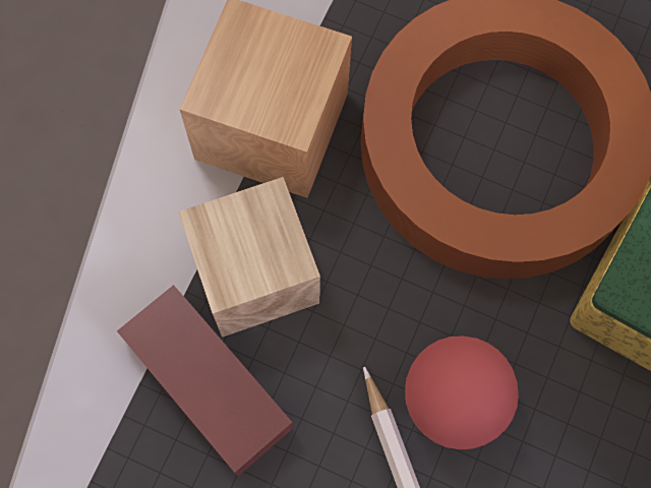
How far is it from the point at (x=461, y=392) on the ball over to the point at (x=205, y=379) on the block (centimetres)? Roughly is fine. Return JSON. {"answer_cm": 9}
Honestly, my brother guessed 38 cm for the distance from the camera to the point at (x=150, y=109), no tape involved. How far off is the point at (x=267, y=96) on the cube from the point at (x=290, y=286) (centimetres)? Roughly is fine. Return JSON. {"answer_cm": 7}
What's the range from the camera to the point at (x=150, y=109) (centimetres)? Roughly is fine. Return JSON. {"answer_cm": 41}
